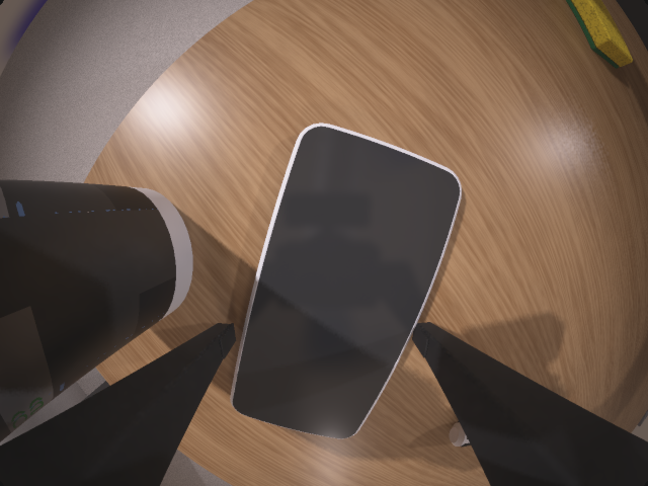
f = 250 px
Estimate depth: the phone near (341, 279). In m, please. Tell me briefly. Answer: The camera is 0.098 m from the phone near (341, 279).
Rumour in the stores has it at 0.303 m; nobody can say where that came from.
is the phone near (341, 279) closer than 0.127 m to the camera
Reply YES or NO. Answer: YES
